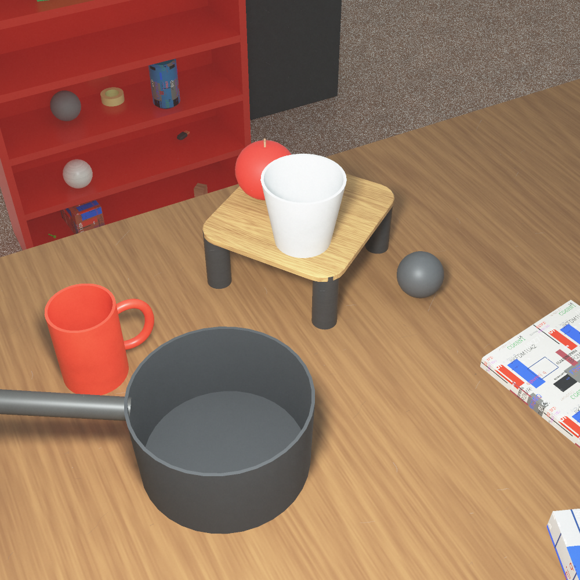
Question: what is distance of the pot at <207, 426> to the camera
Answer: 827 mm.

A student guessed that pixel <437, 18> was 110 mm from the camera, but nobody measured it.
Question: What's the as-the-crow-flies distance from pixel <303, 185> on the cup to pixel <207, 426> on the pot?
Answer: 281 mm.

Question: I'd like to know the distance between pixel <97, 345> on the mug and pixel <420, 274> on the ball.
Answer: 361 mm.

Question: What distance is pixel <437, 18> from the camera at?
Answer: 2916 mm.

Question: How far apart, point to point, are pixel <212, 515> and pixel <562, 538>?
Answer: 303 mm.

